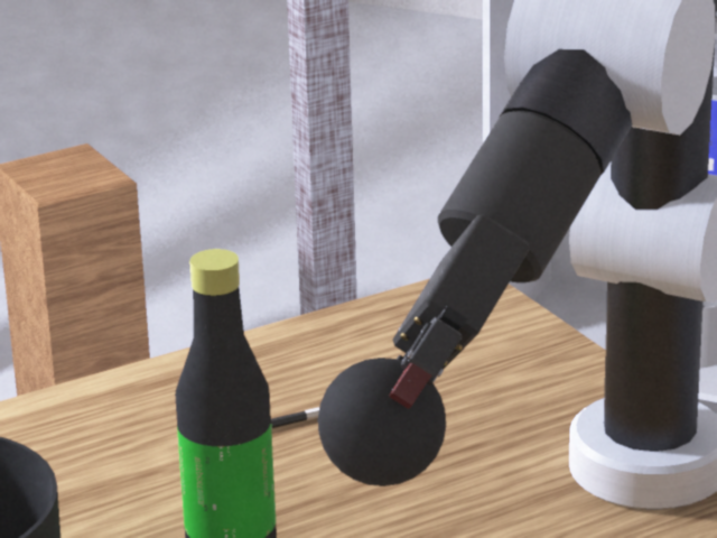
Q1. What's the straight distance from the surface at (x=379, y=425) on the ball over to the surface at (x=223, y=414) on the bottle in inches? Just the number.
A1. 11.1

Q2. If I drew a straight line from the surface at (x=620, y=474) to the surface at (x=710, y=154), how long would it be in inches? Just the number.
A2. 51.2

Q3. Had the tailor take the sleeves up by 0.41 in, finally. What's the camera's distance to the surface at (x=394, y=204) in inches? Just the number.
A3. 157.1

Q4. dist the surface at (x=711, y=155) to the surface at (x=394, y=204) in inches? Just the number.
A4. 50

